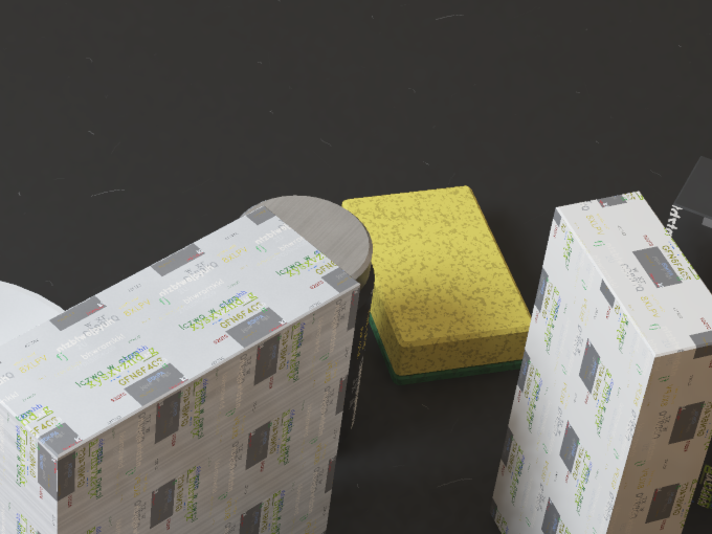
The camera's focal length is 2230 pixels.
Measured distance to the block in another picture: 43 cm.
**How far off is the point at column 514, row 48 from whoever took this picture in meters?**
1.334

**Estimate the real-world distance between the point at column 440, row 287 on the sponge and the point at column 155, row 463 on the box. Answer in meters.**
0.303

